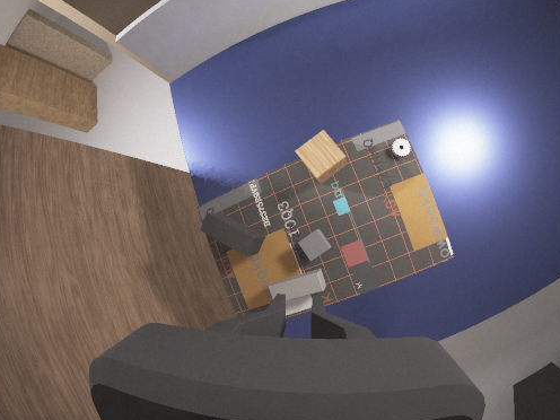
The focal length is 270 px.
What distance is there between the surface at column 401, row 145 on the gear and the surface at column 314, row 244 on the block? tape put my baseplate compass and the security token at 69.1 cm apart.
My estimate is 22 cm.

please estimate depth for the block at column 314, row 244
Around 41.8 cm.

